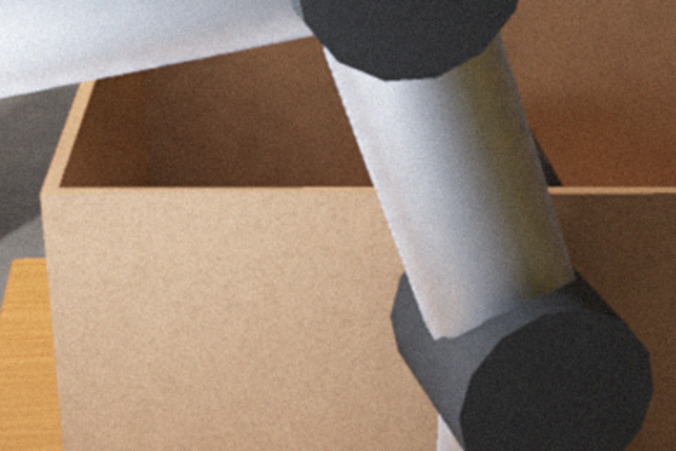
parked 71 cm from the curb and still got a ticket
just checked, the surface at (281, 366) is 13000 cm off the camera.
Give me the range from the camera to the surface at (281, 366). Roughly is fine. 13000 cm can't be right. It looks like about 81 cm.
